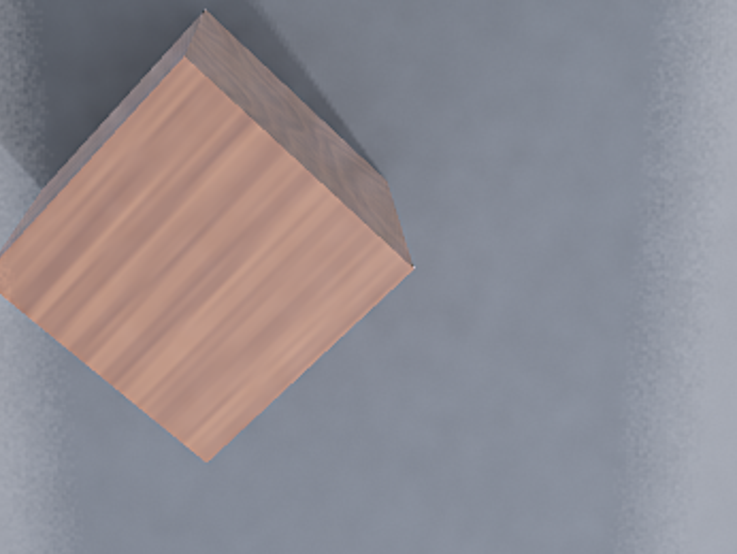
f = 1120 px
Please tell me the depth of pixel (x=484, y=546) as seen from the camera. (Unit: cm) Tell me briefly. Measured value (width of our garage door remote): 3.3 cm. The depth is 26.3 cm.
